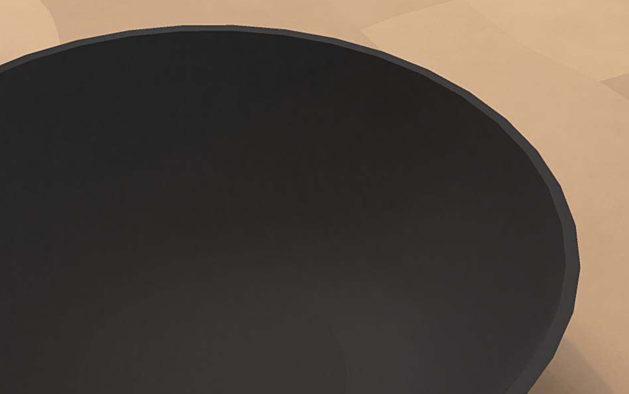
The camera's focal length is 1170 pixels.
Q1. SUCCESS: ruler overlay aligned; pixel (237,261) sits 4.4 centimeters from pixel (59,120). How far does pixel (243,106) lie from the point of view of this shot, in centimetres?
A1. 23.8cm.

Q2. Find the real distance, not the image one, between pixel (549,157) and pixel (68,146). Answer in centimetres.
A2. 11.1cm.

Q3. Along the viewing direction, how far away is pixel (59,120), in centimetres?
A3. 22.8cm.

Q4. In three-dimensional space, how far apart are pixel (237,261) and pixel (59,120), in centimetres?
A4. 4.4cm.

